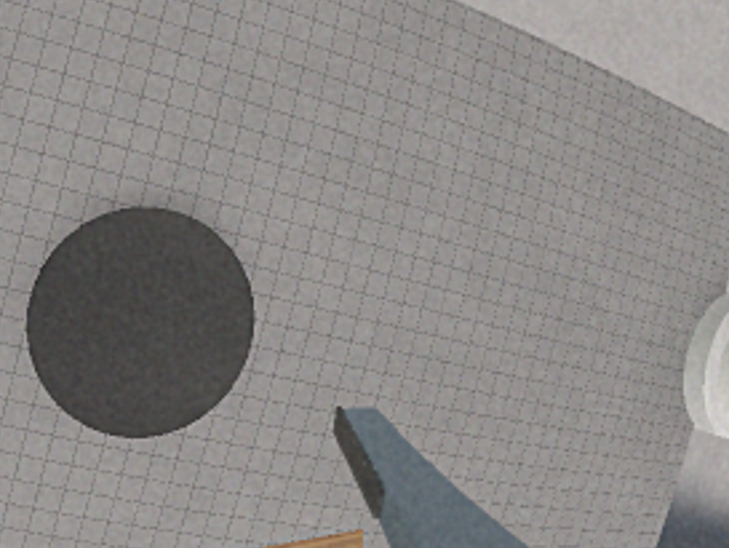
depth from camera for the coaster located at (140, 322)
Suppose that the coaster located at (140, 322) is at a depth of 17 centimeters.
17 centimeters.

